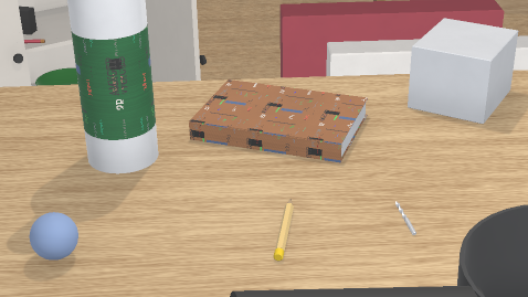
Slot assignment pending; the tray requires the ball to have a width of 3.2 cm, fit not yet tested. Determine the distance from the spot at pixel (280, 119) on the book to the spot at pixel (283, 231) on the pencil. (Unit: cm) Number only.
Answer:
20.1
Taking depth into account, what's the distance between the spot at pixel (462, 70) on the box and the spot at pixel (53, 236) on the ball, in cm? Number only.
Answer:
49.7
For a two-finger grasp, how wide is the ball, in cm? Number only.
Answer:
4.1
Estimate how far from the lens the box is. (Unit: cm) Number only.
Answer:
99.3
